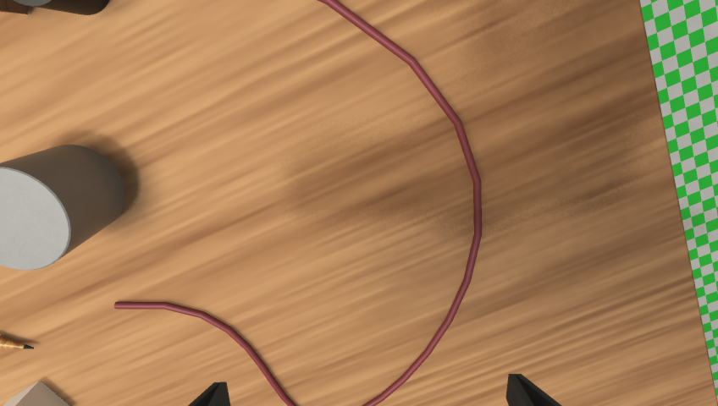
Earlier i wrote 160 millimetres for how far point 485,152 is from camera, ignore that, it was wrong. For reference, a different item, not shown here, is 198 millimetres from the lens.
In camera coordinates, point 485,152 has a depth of 185 millimetres.
